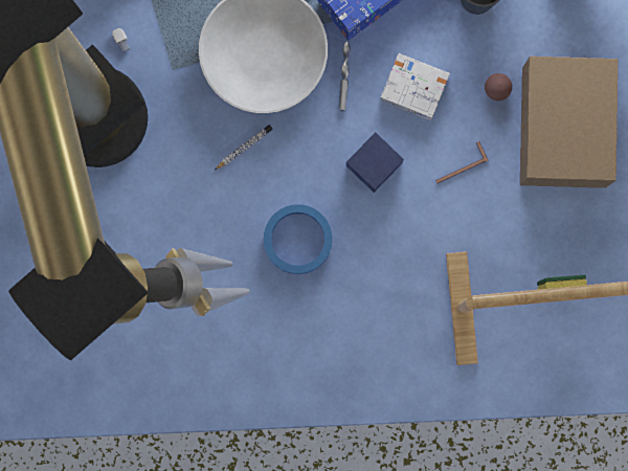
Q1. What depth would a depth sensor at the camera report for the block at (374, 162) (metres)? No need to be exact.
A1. 2.4 m

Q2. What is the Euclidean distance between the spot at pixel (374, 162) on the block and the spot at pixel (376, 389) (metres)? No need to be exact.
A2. 0.3 m

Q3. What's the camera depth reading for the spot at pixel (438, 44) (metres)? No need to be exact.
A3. 2.4 m

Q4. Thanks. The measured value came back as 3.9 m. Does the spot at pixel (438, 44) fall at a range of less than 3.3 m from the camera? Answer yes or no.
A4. no

